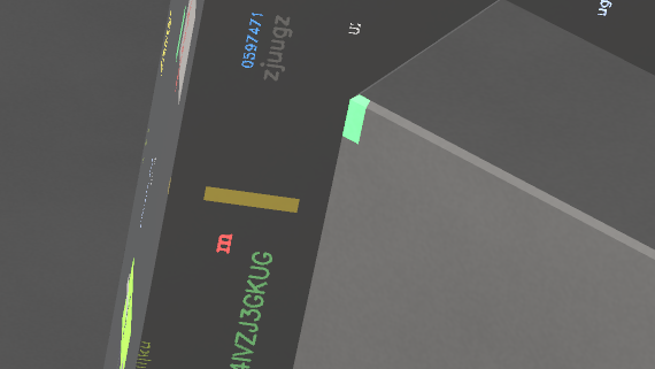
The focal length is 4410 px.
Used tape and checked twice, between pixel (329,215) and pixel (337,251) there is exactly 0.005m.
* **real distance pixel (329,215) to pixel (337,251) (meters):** 0.005
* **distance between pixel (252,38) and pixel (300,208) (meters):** 0.031
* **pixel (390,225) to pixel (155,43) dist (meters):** 0.34
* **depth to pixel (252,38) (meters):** 0.648
